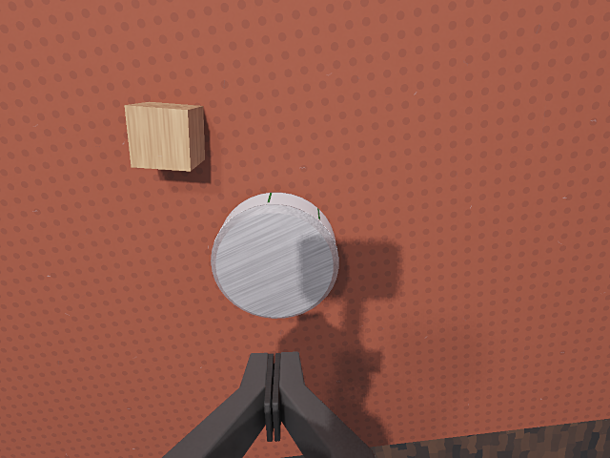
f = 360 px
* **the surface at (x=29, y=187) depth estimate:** 25.2cm
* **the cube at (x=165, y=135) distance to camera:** 20.6cm
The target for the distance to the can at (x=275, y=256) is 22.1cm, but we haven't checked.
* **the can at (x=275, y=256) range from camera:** 23.5cm
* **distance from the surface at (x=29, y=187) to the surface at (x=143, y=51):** 12.6cm
